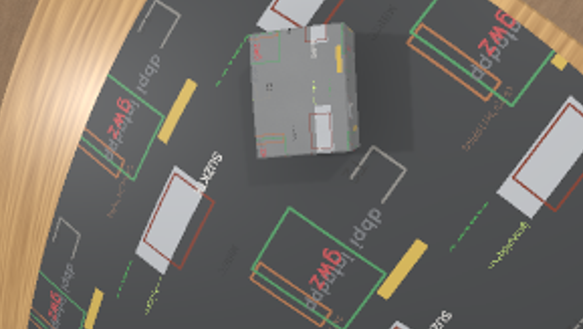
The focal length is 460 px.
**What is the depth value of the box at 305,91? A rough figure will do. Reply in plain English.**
It's 9 in away.

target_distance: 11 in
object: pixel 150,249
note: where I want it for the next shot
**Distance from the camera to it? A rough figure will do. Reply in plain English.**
Maybe 12 in.

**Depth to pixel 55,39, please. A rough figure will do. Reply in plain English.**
It's roughly 12 in from the lens.

